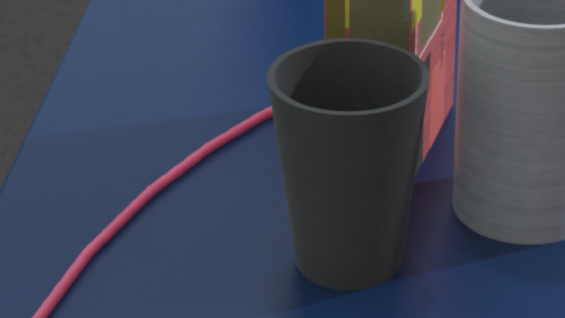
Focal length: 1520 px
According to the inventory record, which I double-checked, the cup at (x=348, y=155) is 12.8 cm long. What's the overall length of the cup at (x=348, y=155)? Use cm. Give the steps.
Physical size ~ 12.8 cm (from the question)
Answer: 12.8 cm
